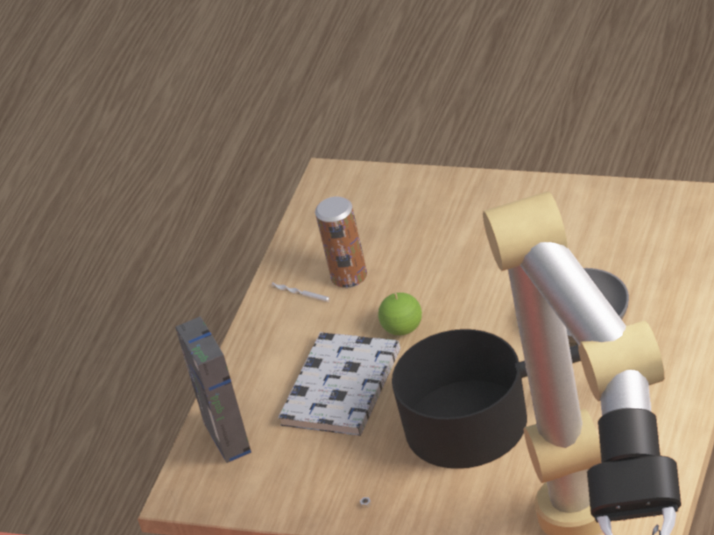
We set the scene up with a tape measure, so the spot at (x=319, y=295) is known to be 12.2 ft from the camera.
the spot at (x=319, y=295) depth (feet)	12.2
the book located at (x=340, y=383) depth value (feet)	11.7
